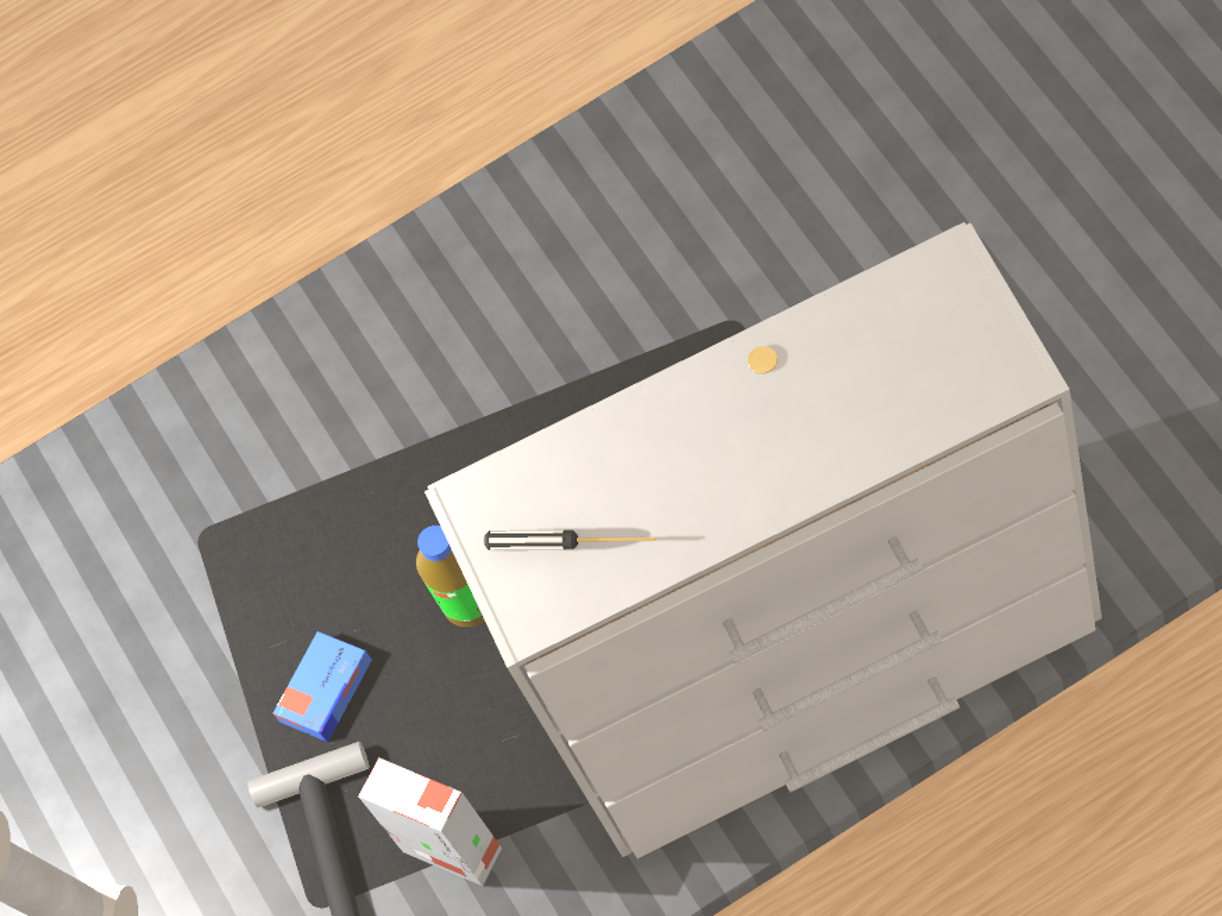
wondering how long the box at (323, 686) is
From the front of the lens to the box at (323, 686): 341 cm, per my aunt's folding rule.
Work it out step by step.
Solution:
Distance from the camera ~ 341.0 cm (given)
Edges: (299, 729), (345, 643)
Span in pixels = sqrt((345 - 299)**2 + (729 - 643)**2) = 98 px
Focal length ~ 3120 px
Physical span = distance from the camera * span in pixels / focal length = 341.0 * 98 / 3120 = 10.7 cm
